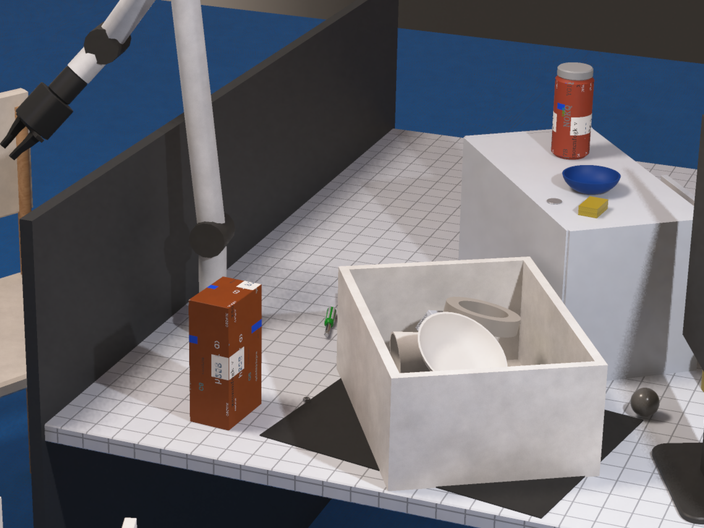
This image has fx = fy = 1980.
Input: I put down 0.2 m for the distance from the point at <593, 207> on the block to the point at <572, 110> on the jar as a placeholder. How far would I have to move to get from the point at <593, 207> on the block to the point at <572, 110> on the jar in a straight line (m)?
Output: 0.27 m
